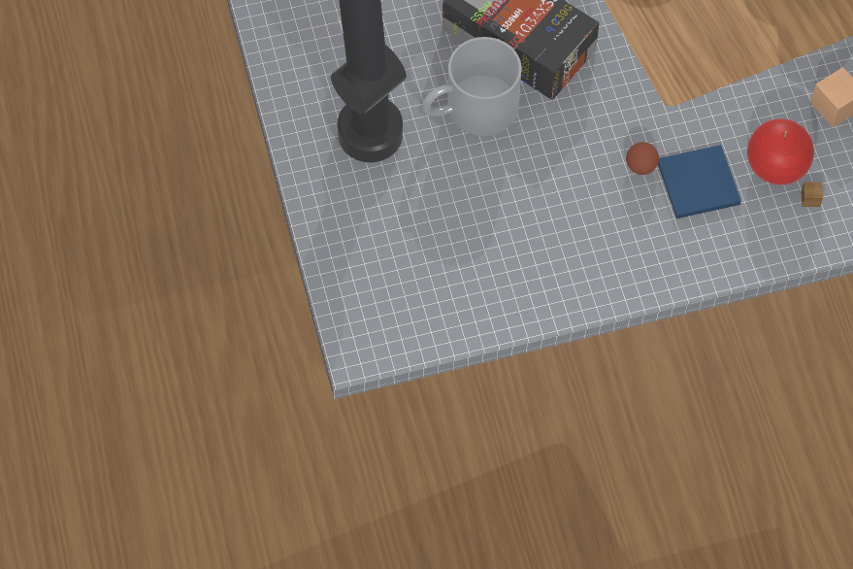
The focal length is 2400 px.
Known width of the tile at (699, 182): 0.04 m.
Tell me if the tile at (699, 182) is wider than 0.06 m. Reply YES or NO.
NO
